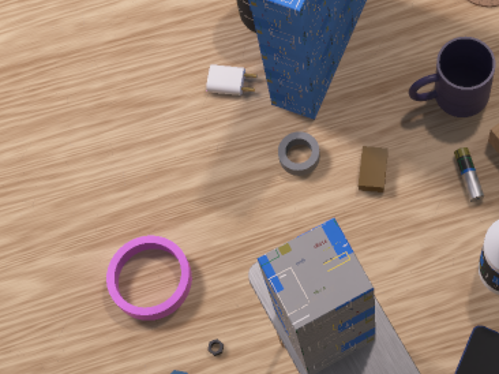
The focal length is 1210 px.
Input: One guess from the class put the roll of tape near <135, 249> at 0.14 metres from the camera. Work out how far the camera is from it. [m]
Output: 1.4
